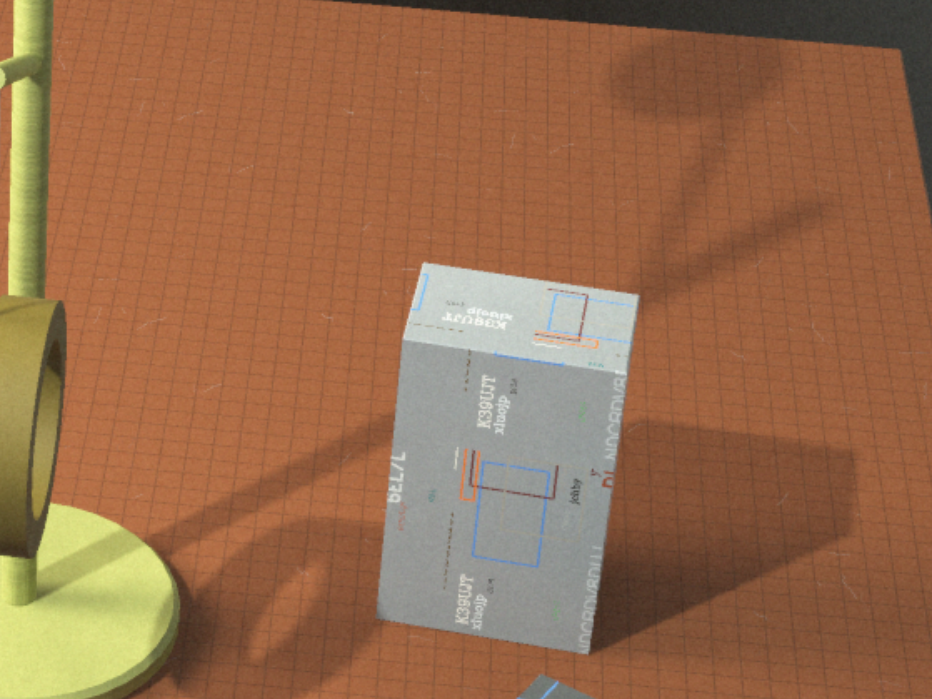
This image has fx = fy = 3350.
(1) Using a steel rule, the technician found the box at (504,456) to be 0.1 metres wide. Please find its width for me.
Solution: 0.1 metres
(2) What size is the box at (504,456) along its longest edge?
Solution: 0.17 metres
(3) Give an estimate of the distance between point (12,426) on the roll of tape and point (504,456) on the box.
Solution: 0.27 metres
